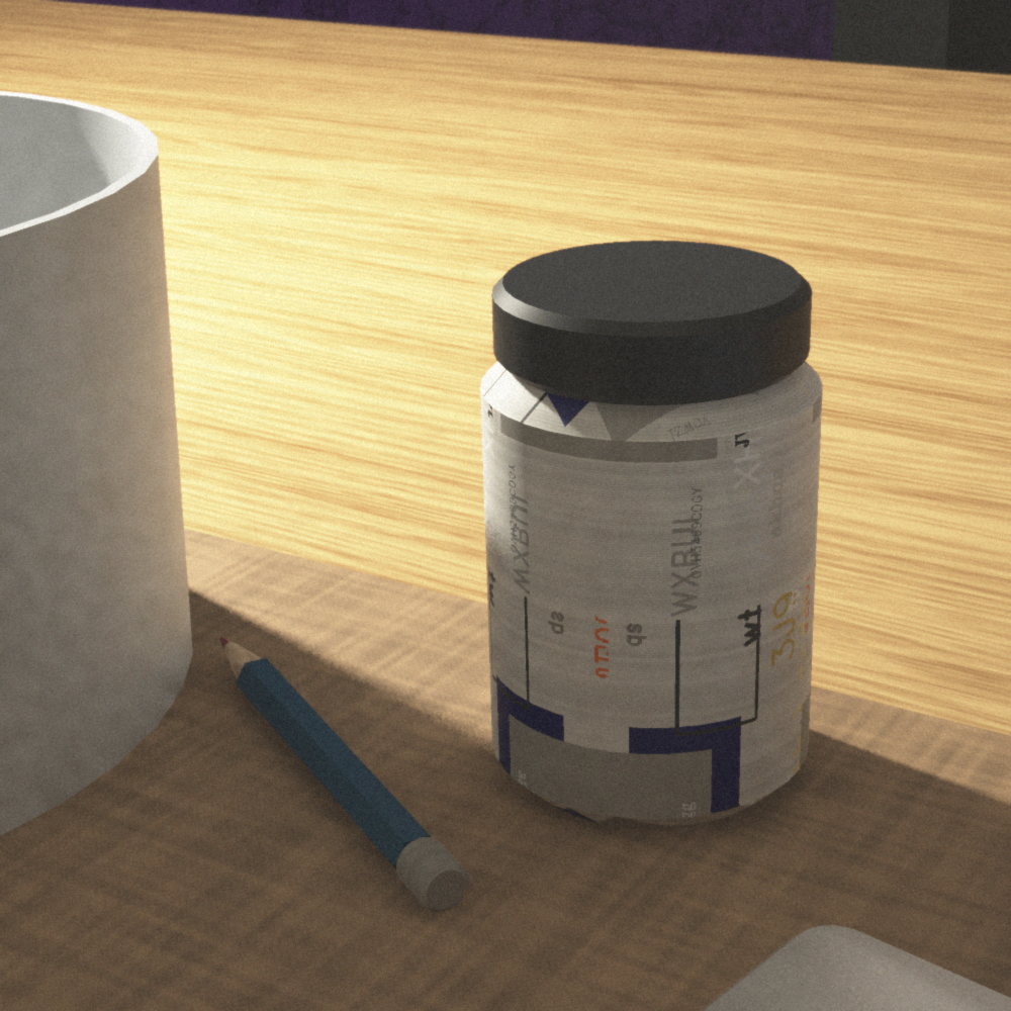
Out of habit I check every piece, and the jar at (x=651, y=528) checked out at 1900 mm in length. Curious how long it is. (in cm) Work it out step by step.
1900 mm can't be right, so I'll go by the picture.
Distance ≈ 36.5 cm
Opposite edges: (651, 241), (651, 828)
Apparent size = 828 - 241 = 587 px
Focal length ≈ 1920 px
Real size = distance × apparent size / focal length = 36.5 × 587 / 1920 = 11.2 cm
